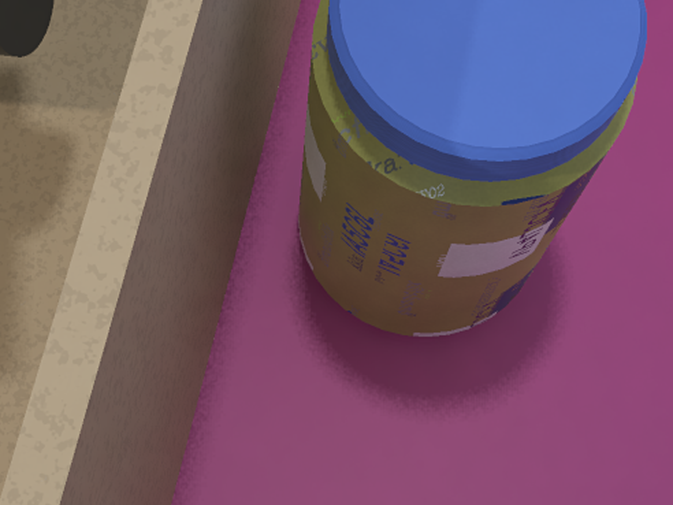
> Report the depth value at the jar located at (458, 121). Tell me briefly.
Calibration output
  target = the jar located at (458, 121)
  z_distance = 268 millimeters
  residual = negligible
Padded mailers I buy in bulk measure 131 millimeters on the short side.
That's 268 millimeters.
